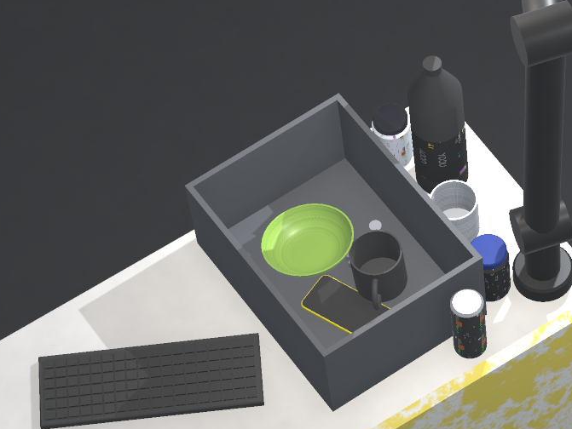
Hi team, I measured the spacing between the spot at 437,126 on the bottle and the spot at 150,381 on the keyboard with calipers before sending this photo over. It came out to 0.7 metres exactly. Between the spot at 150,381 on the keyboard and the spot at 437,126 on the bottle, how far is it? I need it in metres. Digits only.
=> 0.7
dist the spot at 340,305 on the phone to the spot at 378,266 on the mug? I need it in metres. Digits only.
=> 0.1
